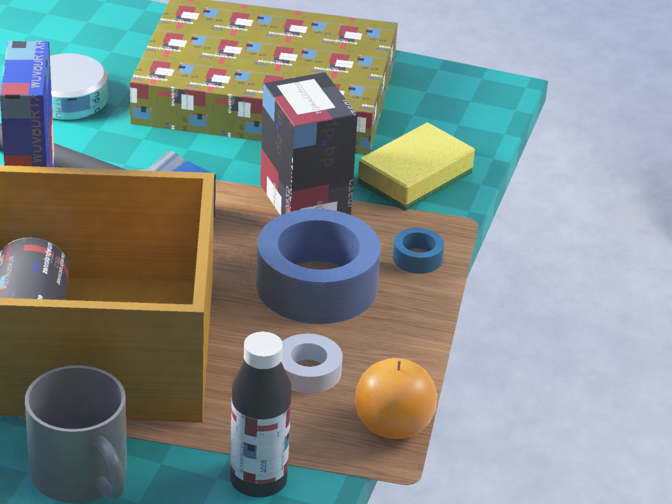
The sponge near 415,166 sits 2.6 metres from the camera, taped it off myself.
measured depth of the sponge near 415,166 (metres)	2.6
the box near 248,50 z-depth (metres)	2.77
